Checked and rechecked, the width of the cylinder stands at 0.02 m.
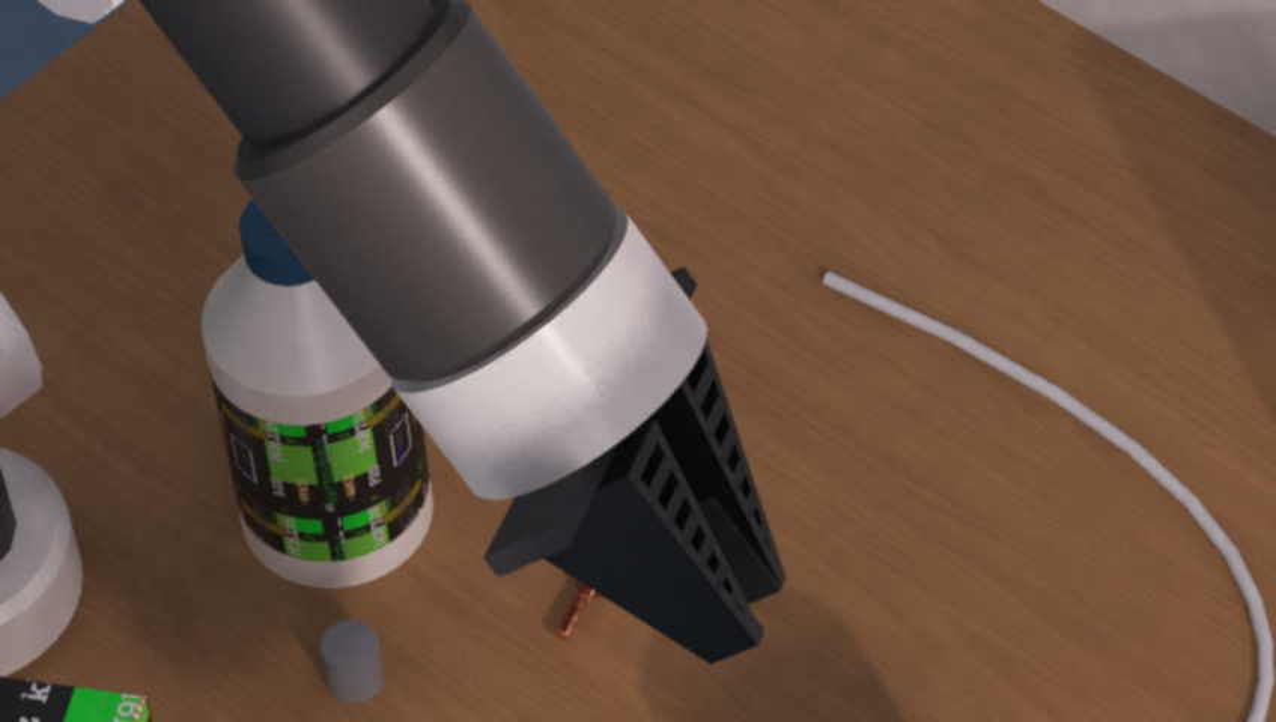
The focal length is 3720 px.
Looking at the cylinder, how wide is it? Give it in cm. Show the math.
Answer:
Actual size = 2.0 cm (given)
Answer: 2.0 cm
